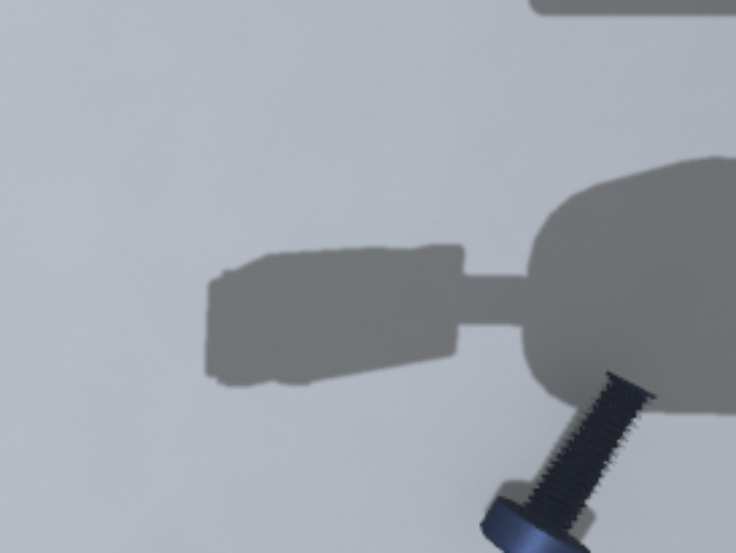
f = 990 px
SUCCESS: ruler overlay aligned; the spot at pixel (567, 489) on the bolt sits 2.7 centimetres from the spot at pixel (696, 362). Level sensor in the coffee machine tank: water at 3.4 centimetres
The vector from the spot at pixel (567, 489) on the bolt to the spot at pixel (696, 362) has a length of 2.7 centimetres.
